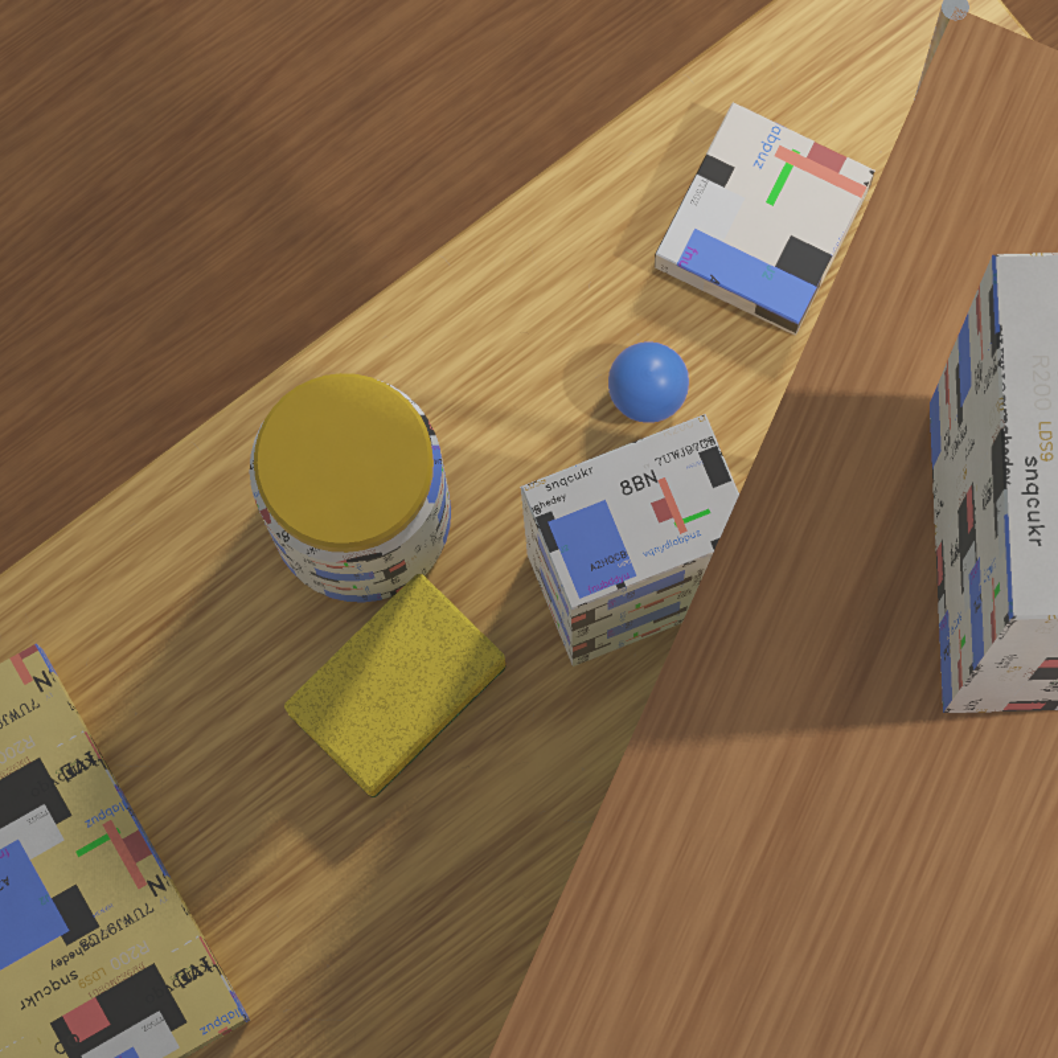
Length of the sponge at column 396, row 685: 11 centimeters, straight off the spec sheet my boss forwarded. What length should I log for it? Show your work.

Real size = 11.0 cm (your figure)
No estimate is needed, so the answer is 11.0 cm.
